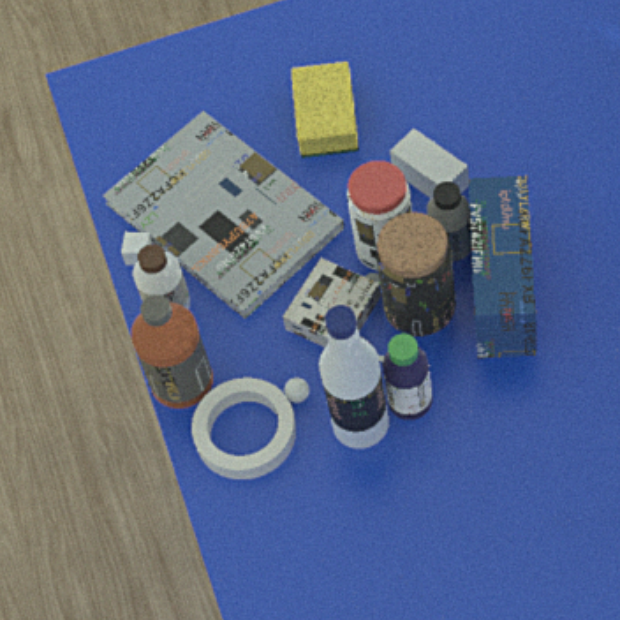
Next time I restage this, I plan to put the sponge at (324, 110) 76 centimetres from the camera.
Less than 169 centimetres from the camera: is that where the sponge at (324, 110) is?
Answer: no
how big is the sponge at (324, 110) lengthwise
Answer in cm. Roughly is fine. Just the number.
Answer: 11
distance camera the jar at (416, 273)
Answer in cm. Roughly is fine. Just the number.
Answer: 191
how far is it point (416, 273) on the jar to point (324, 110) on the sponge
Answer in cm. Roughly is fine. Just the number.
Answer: 32
